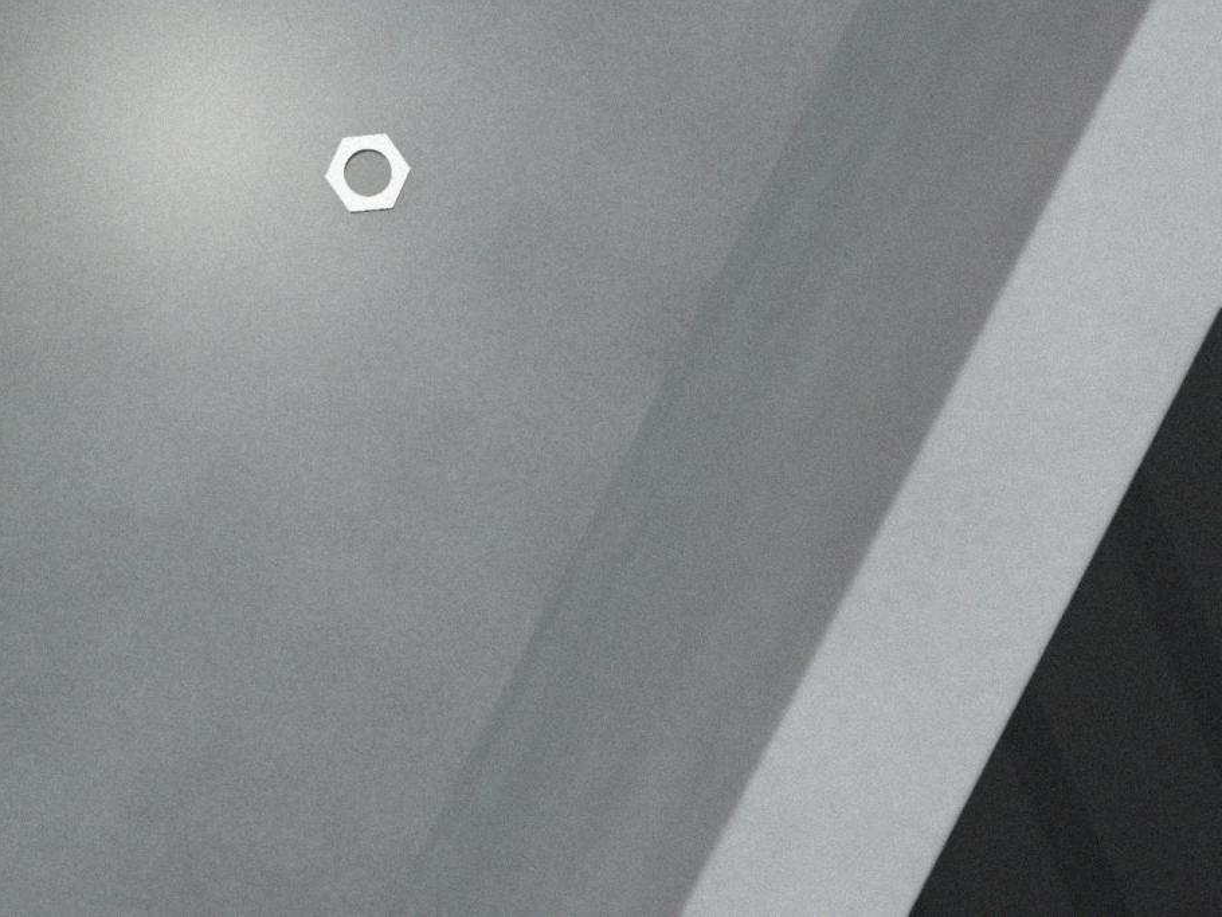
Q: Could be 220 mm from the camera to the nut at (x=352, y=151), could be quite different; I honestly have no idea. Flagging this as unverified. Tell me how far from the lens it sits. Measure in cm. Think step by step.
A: True size ≈ 1.1 cm
Opposite edges: (326, 177), (408, 170)
Apparent size = √((408 - 326)² + (177 - 170)²) = 82 px
Focal length ≈ 2330 px
Depth = focal length × true size / apparent size = 2330 × 1.1 / 82 = 31.3 cm
